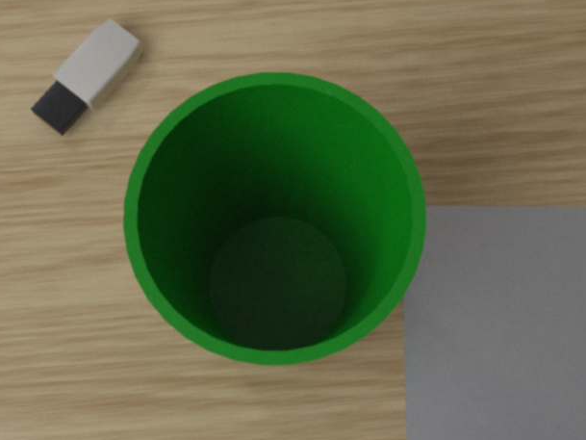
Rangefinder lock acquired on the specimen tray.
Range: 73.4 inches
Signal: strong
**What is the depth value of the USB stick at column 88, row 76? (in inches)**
~12.4 inches

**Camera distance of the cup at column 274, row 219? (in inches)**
~12.1 inches

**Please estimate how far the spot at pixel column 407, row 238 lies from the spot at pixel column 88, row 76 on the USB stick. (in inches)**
~5.2 inches

